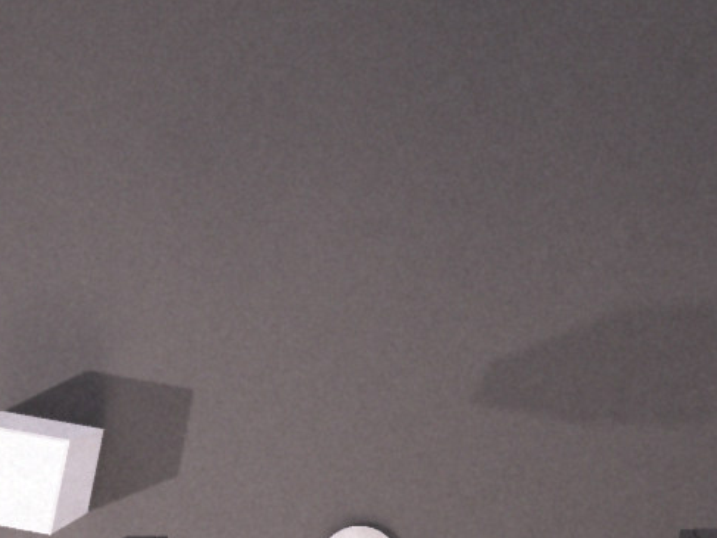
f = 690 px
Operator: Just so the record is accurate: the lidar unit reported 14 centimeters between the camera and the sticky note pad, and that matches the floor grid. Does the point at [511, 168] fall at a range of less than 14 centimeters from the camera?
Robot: Nope
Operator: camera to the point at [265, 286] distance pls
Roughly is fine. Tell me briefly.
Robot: The camera is 21 centimeters from the point at [265, 286].
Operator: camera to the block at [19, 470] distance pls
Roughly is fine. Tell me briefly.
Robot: I'd estimate 18 centimeters.
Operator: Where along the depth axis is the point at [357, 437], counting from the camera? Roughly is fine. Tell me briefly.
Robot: I'd say 21 centimeters.
